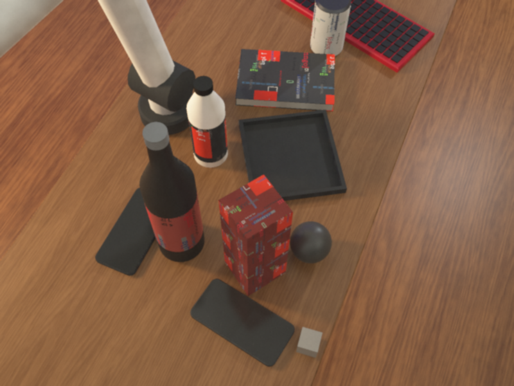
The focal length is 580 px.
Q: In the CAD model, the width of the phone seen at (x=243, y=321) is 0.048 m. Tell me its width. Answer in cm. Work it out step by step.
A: True size ≈ 4.8 cm (your figure)
No estimate is needed, so the answer is 4.8 cm.
